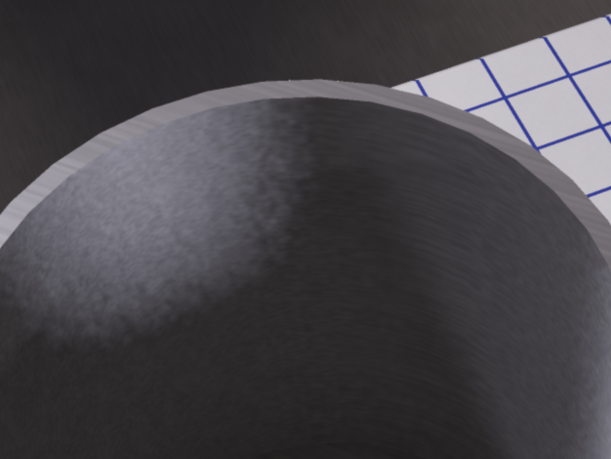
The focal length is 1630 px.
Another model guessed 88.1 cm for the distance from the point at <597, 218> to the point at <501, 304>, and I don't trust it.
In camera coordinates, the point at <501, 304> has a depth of 23.6 cm.
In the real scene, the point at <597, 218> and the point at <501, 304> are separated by 3.7 cm, point to point.
